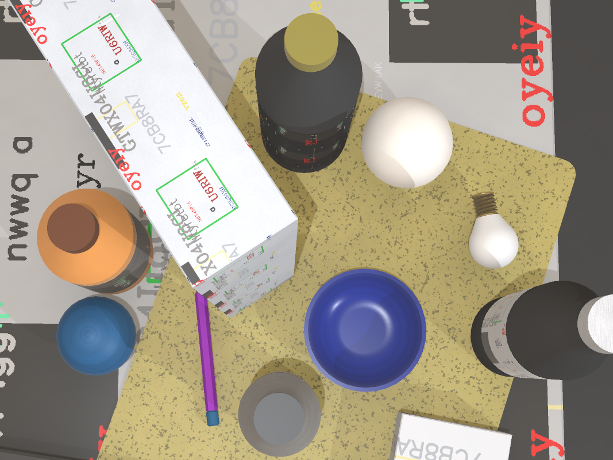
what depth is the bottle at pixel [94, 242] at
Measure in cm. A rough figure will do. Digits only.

59

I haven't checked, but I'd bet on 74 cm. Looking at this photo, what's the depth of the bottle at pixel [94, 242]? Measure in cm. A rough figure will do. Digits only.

59

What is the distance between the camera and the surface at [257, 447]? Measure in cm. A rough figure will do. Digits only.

60

